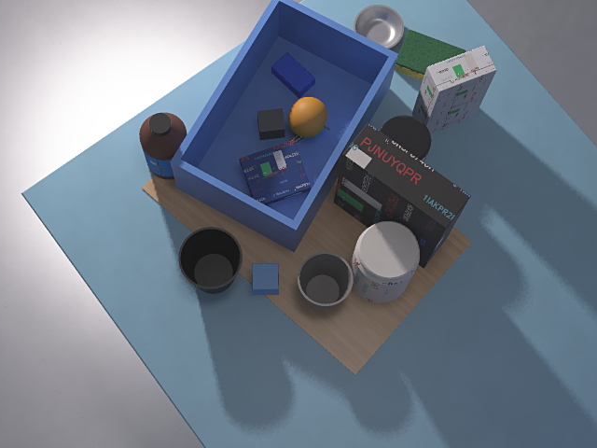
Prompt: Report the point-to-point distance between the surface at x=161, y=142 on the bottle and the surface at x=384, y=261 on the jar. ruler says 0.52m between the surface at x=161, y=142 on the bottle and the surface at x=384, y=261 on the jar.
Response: 0.52m

